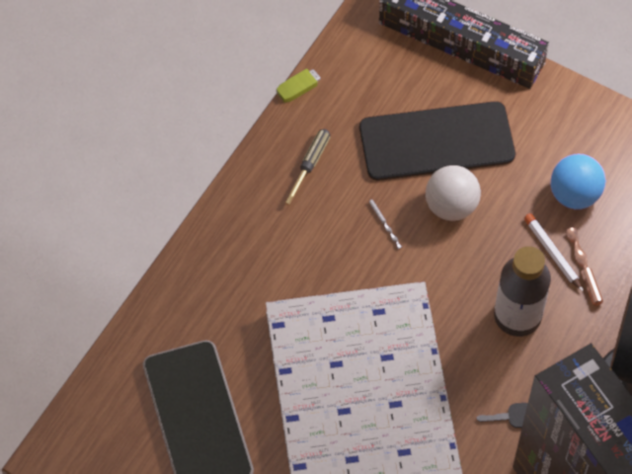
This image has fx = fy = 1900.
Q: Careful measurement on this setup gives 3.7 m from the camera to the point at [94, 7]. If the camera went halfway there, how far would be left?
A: 1.85 m
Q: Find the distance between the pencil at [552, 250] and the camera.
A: approximately 2.34 m
